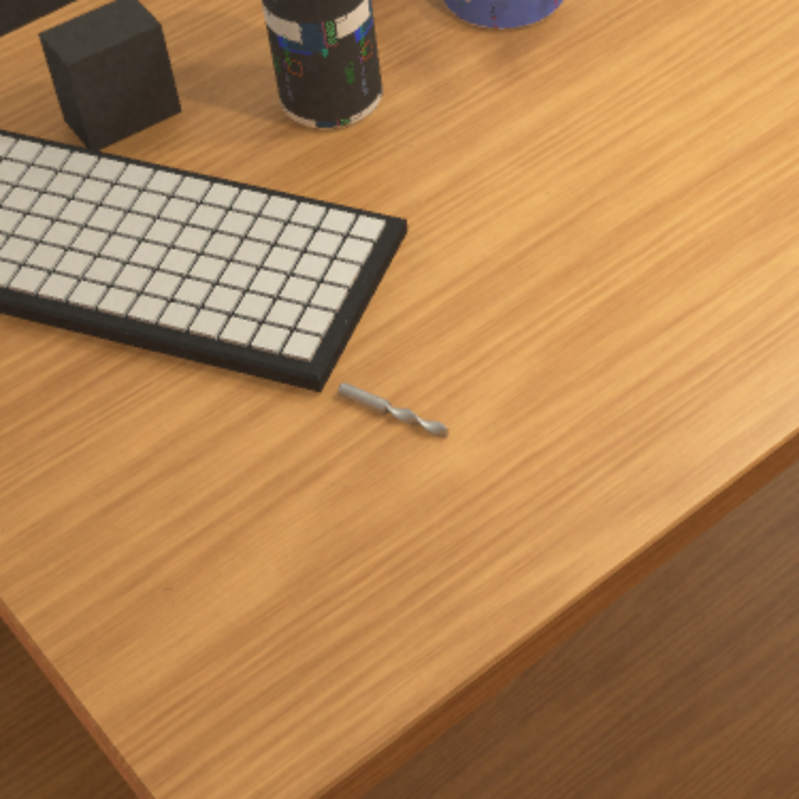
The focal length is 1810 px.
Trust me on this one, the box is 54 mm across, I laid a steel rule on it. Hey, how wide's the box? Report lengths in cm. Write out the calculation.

Real span ≈ 5.4 cm (your figure)
There's nothing to calculate: the width is 5.4 cm.
